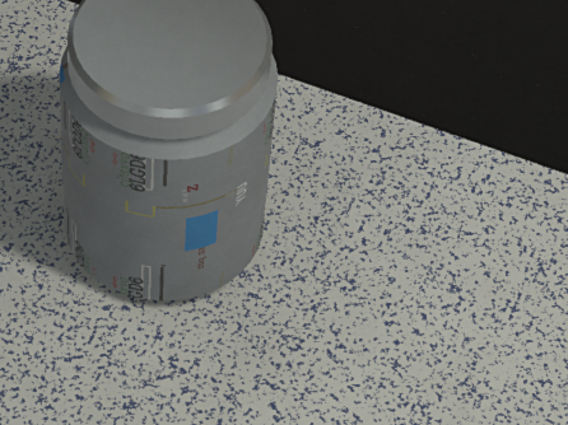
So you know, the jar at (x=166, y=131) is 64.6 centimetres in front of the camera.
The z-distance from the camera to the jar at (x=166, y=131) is 64.6 centimetres.
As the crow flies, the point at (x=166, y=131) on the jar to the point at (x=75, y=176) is 5.3 centimetres.
